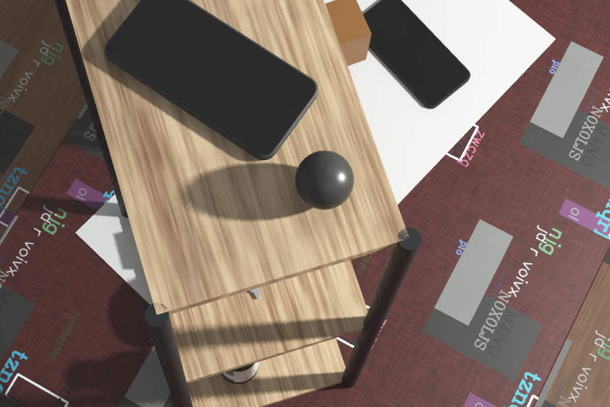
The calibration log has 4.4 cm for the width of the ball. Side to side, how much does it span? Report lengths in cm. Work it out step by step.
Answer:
True size ≈ 4.4 cm (as stated)
No estimate is needed, so the answer is 4.4 cm.
